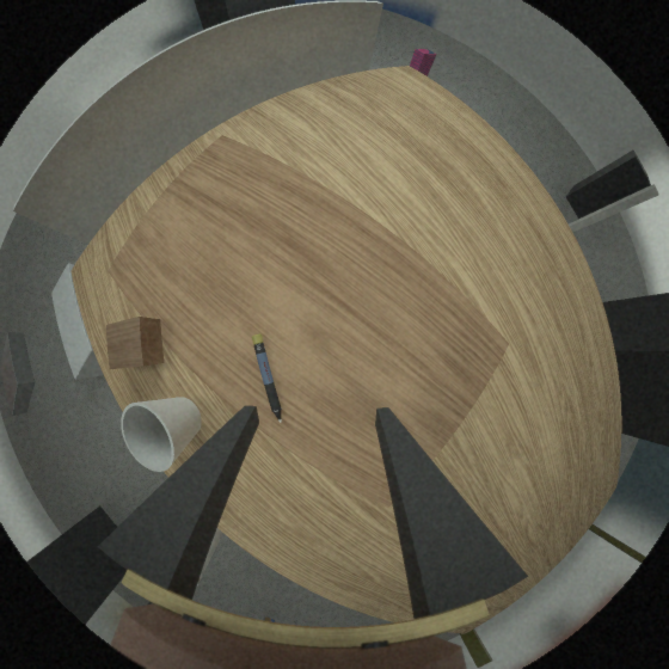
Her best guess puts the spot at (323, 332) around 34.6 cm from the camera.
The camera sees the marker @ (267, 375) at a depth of 23.4 cm.
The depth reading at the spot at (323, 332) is 24.9 cm.
